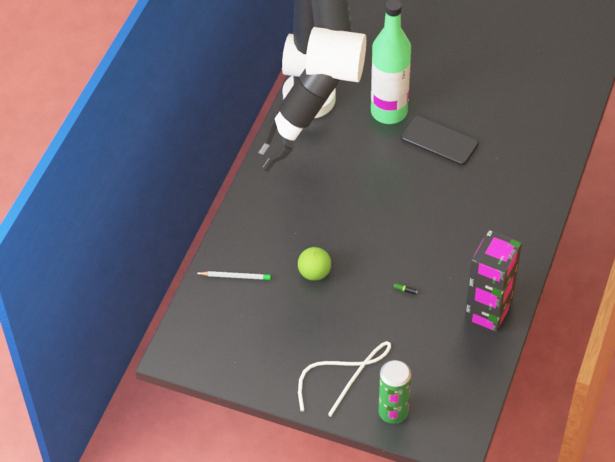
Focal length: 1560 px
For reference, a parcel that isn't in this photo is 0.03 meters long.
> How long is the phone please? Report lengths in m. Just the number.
0.15
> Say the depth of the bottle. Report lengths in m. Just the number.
3.07
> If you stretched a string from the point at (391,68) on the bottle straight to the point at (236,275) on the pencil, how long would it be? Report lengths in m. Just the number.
0.51
